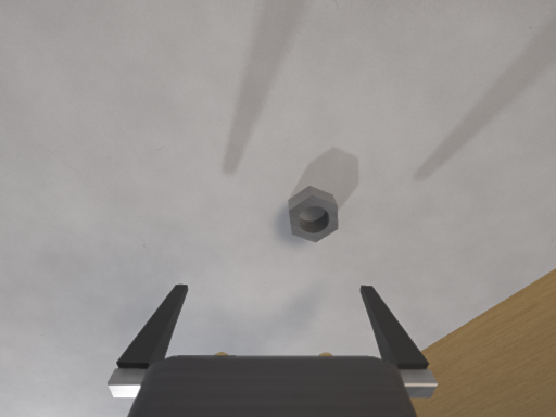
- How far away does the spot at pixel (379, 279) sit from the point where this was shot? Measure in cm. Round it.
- Approximately 18 cm.
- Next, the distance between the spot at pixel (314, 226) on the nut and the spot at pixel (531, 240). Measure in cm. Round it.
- Roughly 14 cm in a straight line.
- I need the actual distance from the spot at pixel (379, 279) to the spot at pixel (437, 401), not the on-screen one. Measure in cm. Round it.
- approx 208 cm
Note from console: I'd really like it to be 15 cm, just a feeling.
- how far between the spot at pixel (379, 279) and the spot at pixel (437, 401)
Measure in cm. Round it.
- I get 208 cm.
